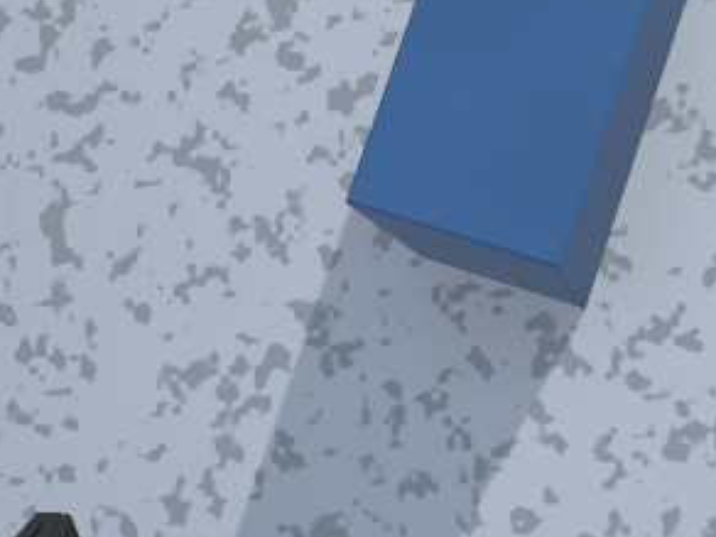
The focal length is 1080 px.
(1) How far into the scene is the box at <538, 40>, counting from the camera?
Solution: 22 centimeters
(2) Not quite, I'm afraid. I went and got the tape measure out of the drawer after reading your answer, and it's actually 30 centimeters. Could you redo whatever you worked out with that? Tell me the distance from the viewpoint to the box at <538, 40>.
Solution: 30 centimeters
